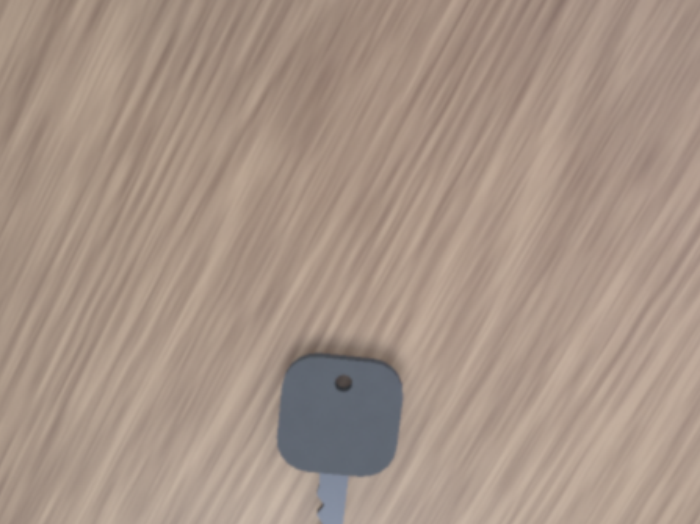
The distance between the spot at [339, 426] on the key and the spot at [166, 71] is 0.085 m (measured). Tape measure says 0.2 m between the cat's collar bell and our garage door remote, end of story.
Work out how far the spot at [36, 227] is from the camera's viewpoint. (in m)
0.194
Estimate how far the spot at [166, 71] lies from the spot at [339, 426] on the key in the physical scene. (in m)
0.085
